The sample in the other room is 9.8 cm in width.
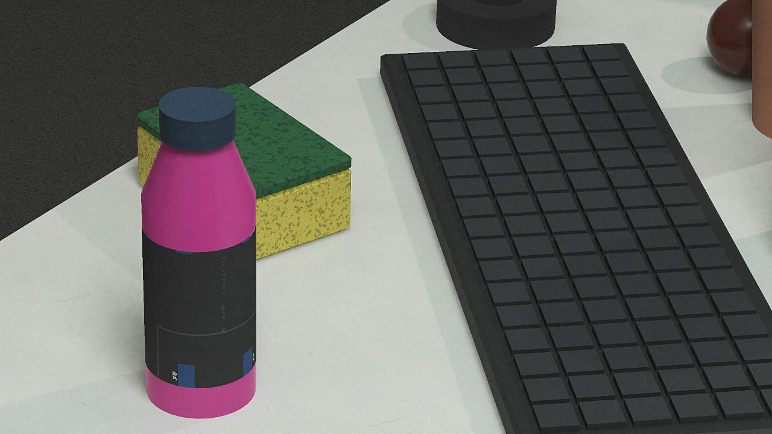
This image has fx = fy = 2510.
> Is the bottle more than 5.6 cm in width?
No
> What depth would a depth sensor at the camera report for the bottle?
99.1 cm
